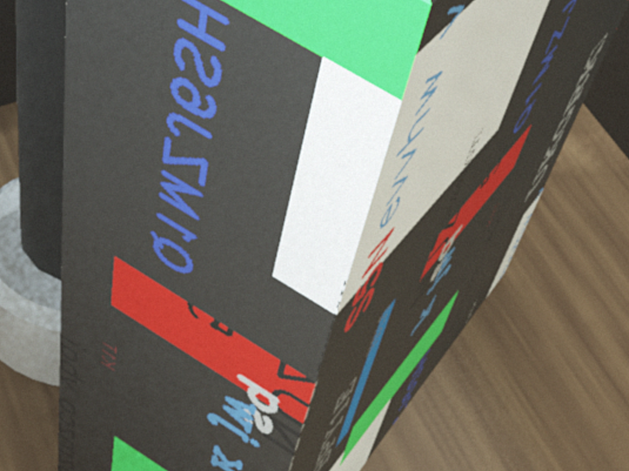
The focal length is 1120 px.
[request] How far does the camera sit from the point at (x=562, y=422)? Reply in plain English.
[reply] That's 36.8 cm.
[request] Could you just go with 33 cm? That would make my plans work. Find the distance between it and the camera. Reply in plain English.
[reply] I'd estimate 36.8 cm.
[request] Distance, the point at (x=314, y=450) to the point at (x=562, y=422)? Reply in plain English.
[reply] Around 14.2 cm.
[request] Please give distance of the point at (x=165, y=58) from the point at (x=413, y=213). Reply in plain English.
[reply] Around 5.6 cm.
